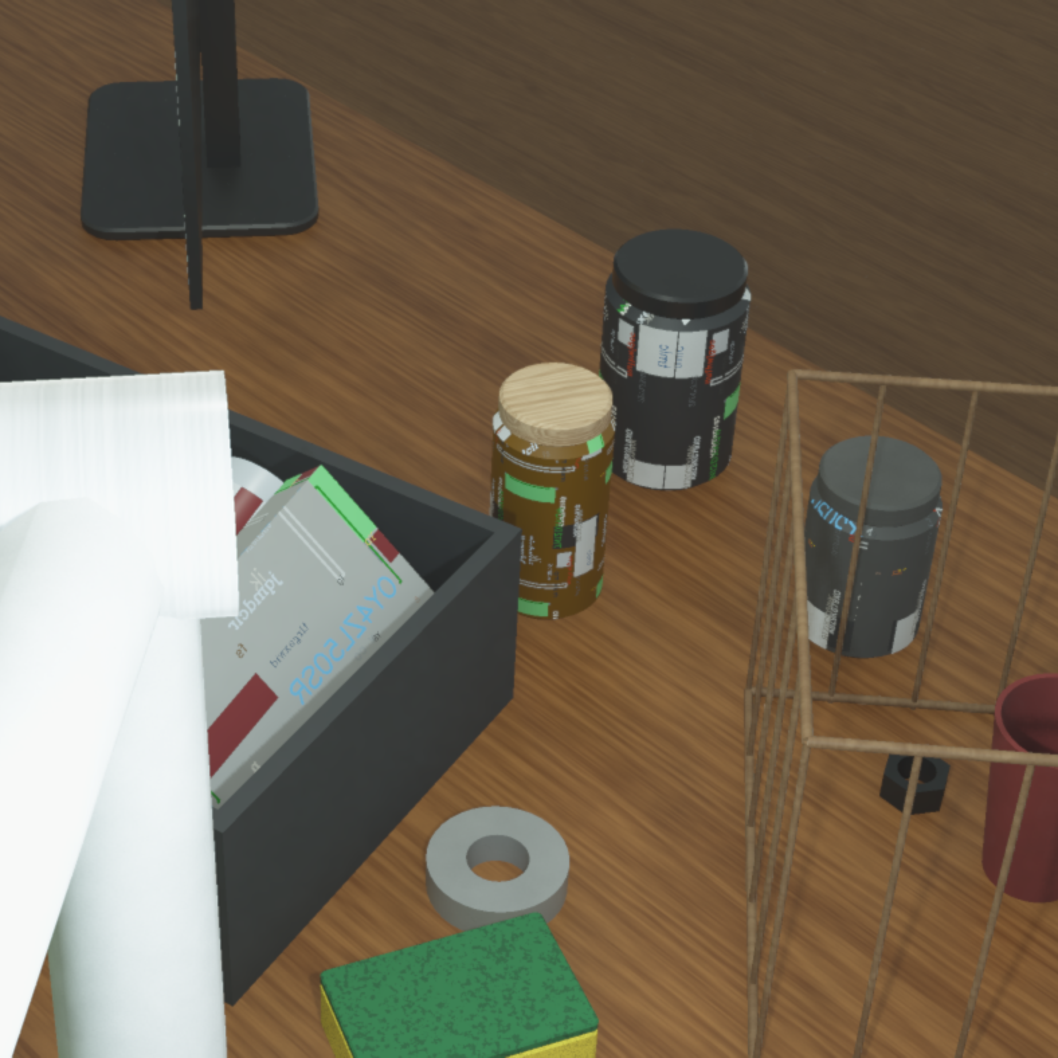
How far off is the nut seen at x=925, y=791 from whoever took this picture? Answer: I'd say 1212 mm.
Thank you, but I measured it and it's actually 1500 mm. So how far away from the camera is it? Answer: 1500 mm.
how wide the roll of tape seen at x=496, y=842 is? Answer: 88 mm
